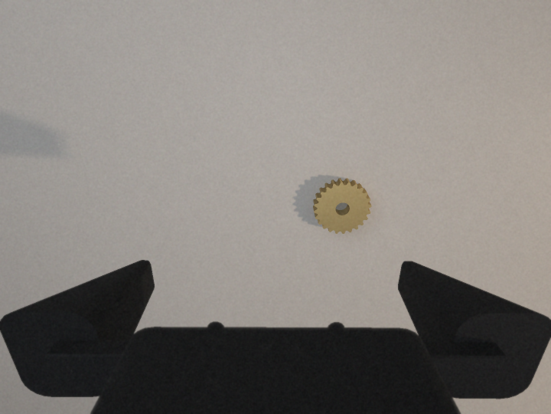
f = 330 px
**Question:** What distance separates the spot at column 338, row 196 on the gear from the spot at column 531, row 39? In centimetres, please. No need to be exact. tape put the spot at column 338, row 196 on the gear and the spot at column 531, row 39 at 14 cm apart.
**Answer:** 14 cm

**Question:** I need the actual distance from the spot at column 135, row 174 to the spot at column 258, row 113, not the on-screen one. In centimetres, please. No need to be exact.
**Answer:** Roughly 9 cm

